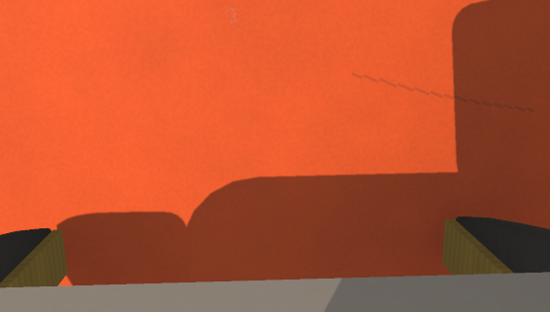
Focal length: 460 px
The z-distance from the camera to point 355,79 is 4 inches.
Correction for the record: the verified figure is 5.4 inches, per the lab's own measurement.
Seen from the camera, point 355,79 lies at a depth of 5.4 inches.
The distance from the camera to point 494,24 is 5.3 inches.
